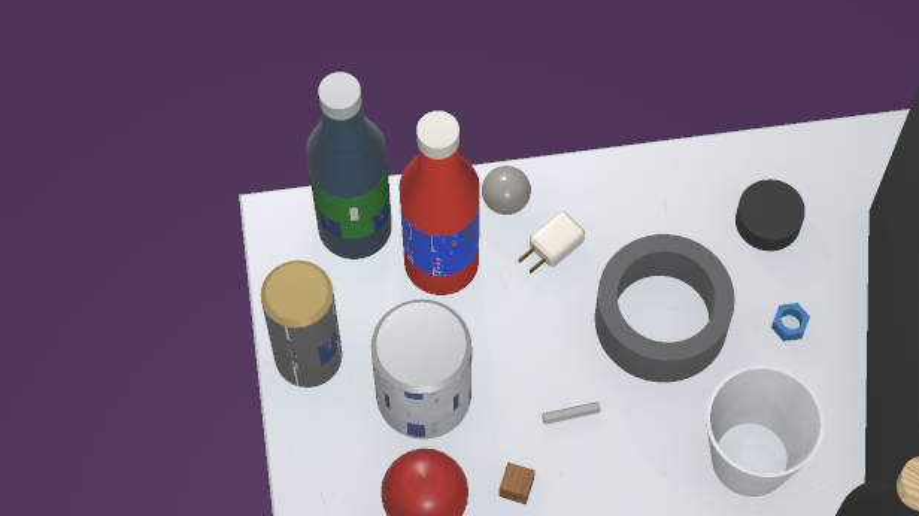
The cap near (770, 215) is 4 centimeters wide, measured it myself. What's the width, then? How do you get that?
True span = 4.0 cm, as given
Answer: 4.0 cm
